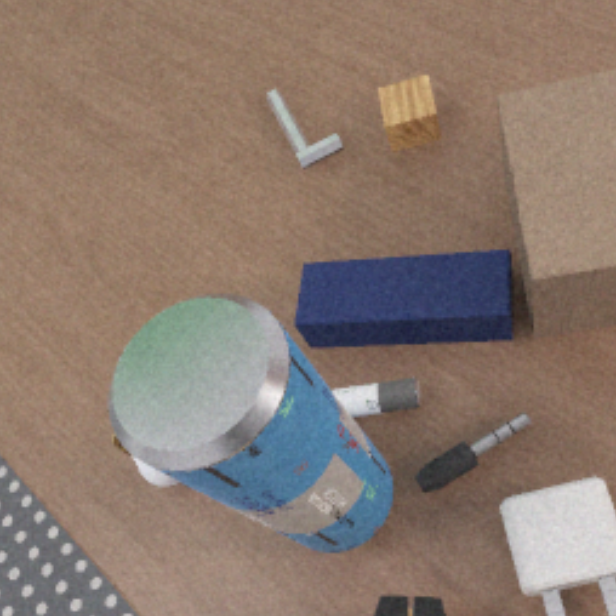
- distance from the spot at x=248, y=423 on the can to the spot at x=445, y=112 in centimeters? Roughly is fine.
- 28 cm
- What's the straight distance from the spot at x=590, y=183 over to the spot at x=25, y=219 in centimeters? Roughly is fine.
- 35 cm
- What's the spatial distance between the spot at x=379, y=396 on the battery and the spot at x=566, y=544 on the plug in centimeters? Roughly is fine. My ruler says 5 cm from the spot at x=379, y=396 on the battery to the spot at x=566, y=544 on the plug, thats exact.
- 5 cm
